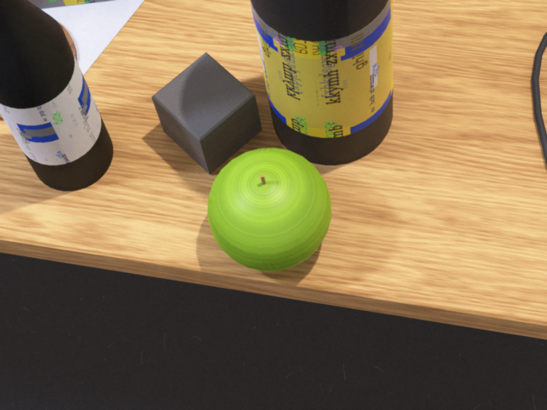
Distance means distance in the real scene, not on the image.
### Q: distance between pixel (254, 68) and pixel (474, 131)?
I'd say 170mm.

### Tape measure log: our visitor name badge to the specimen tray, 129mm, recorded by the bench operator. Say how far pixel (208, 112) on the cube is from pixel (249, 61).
approx 93mm

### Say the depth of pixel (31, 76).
That's 709mm.

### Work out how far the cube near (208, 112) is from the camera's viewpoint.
The cube near (208, 112) sits about 794mm away.

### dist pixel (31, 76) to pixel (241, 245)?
~168mm

